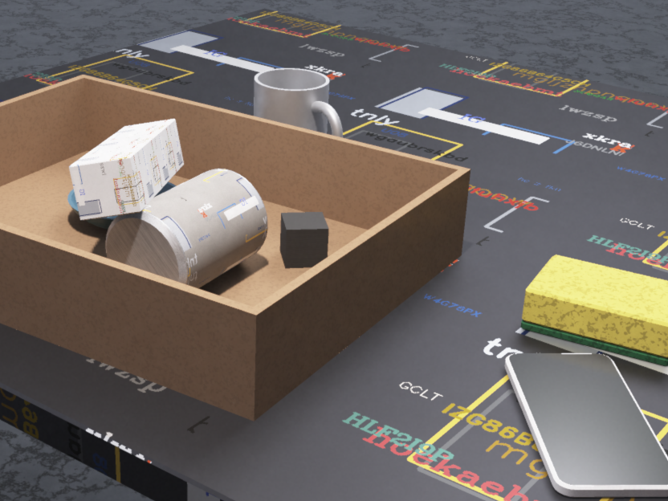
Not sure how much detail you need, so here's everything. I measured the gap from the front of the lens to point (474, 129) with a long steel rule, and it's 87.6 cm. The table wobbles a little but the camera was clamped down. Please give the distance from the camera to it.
87.6 cm

